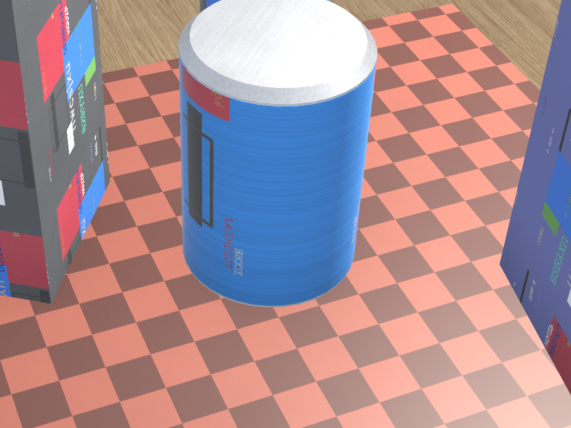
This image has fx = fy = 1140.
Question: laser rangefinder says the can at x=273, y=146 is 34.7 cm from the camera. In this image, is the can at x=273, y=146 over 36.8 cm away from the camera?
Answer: Nope.

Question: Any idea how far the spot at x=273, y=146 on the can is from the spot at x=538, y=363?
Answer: 12 cm

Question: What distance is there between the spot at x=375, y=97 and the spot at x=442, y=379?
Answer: Straight line: 15.9 cm.

